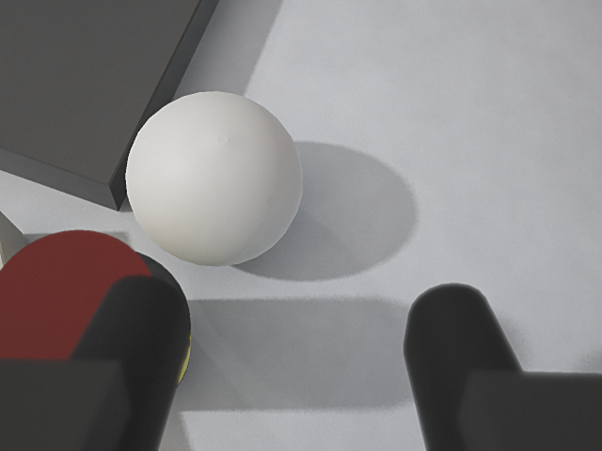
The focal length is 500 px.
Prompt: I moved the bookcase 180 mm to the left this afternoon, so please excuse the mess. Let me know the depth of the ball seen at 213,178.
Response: 164 mm

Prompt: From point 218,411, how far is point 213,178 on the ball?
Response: 98 mm

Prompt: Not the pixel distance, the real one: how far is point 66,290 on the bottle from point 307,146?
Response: 171 mm

